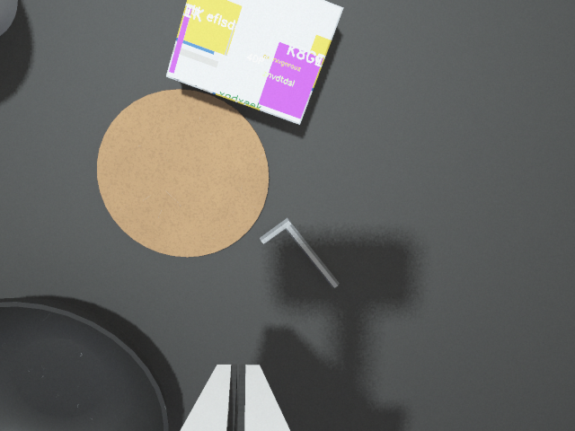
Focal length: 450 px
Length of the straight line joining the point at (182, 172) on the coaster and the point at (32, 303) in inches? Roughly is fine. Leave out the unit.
4
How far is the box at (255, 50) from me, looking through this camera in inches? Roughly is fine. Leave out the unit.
8
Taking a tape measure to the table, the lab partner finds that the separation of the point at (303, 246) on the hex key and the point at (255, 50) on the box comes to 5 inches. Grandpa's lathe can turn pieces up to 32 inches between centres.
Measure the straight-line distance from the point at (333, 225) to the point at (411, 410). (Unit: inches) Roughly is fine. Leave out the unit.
6
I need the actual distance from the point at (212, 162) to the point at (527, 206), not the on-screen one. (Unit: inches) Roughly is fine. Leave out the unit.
8
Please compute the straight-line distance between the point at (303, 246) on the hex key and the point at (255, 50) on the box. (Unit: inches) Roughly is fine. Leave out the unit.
5
